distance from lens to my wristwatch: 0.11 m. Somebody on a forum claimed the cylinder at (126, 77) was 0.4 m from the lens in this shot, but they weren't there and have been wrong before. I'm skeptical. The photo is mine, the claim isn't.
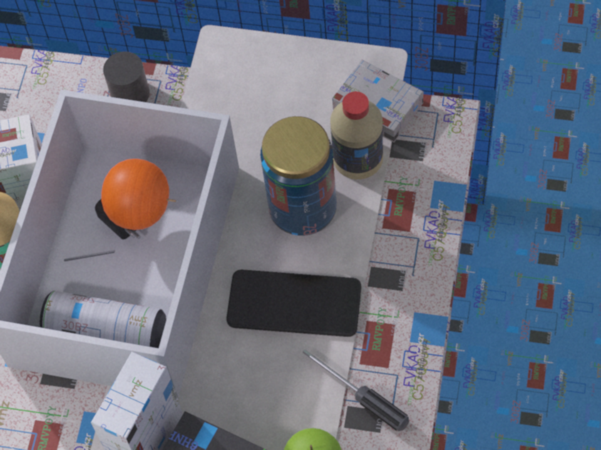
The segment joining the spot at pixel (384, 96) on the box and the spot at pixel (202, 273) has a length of 0.32 m.
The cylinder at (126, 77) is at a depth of 1.84 m.
